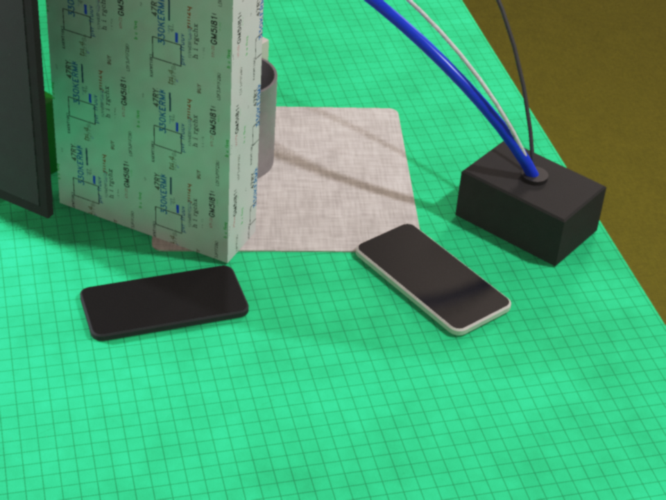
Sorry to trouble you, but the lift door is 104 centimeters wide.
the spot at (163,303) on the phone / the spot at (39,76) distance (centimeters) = 26
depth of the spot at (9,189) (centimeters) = 131
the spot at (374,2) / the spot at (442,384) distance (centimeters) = 39
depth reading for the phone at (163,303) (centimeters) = 135
